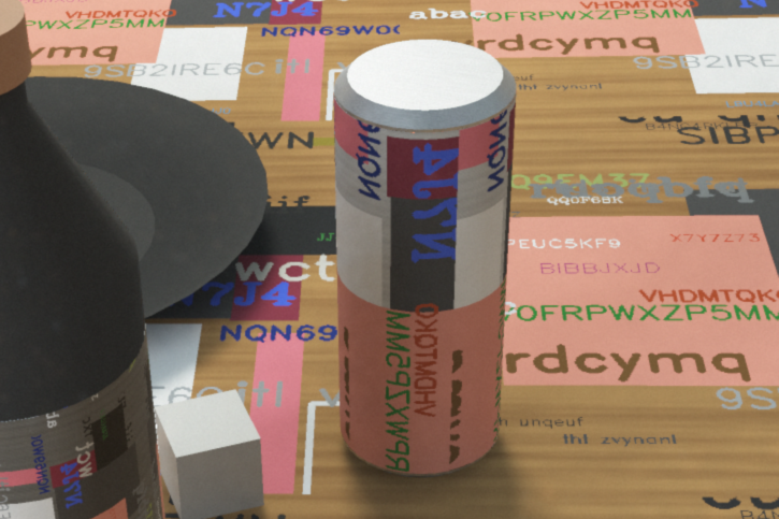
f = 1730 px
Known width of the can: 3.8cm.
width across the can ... 3.8cm
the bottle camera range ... 29.1cm
